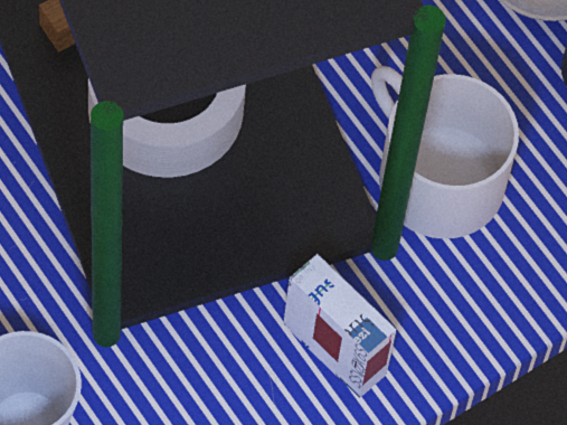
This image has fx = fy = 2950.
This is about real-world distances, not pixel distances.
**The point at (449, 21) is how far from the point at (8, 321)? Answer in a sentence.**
It's about 0.4 meters.

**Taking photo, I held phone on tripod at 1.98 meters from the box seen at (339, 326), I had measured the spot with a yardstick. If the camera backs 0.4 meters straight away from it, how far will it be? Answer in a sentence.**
Going by the figure you gave, it's 2.38 meters.

